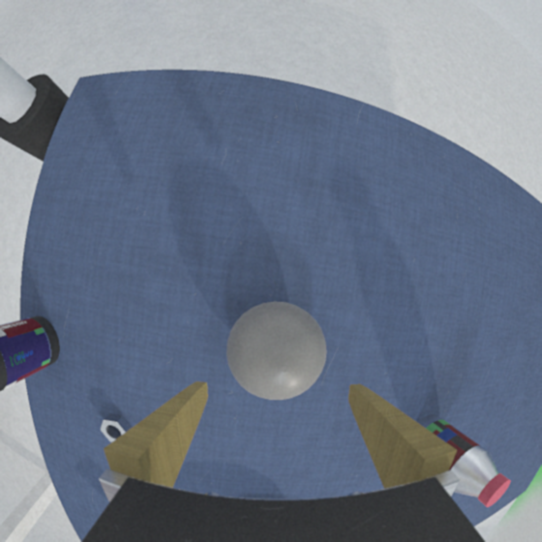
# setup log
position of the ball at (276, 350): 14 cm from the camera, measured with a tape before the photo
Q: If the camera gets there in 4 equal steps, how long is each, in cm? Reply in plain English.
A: That would be 3.5 cm.
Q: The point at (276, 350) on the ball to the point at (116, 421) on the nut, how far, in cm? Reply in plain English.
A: Straight line: 17.5 cm.
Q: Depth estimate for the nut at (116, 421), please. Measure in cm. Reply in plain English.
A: The camera is 17.9 cm from the nut at (116, 421).
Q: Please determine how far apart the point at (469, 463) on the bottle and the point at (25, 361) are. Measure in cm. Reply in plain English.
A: Straight line: 38.8 cm.
